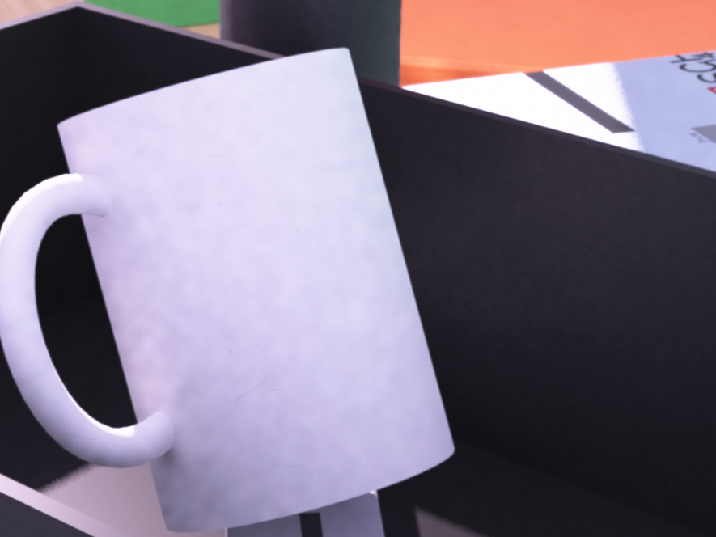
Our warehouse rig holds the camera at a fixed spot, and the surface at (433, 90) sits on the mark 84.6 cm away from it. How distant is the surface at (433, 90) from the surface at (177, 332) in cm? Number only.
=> 44.5
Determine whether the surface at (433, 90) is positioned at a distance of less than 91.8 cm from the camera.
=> Yes.
